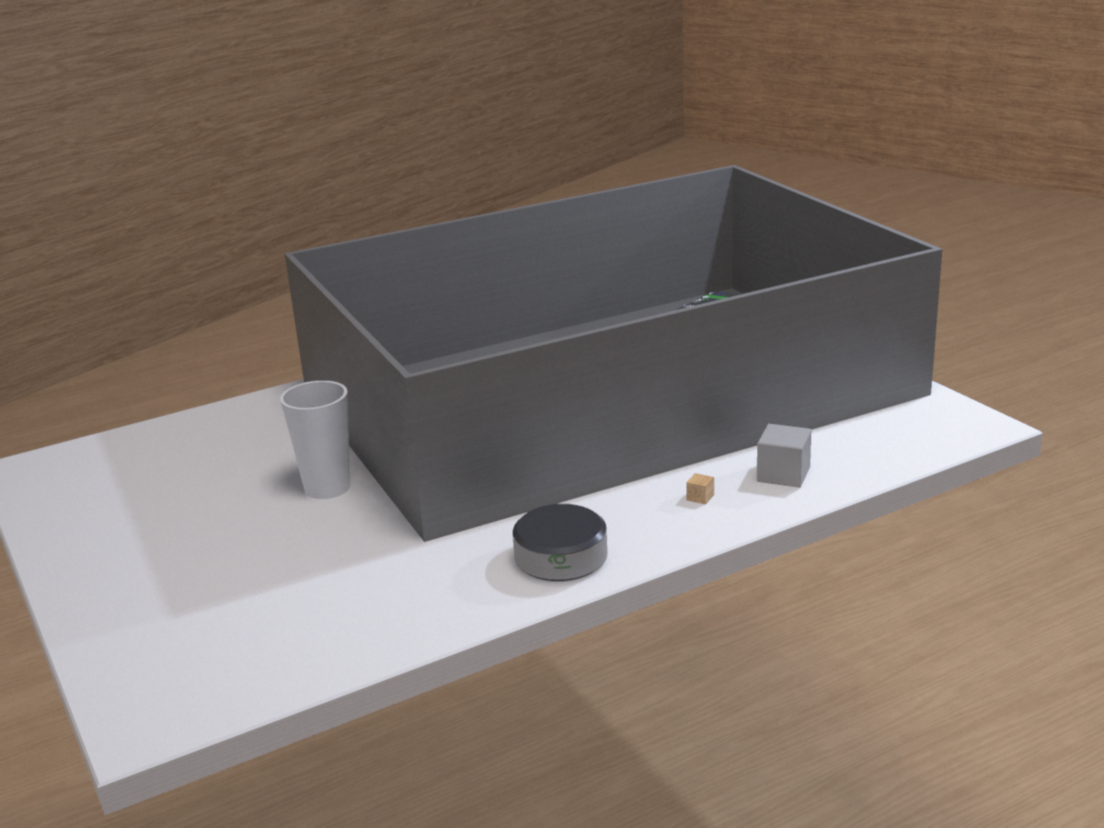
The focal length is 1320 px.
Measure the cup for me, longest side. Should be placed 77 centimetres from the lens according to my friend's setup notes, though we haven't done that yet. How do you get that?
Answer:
Distance from the camera ≈ 132.8 cm
Edges: (313, 381), (317, 498)
Span in pixels = √((317 − 313)² + (498 − 381)²) = 117 px
Real span = distance from the camera × span in pixels ÷ focal length = 132.8 × 117 ÷ 1320 = 11.8 cm
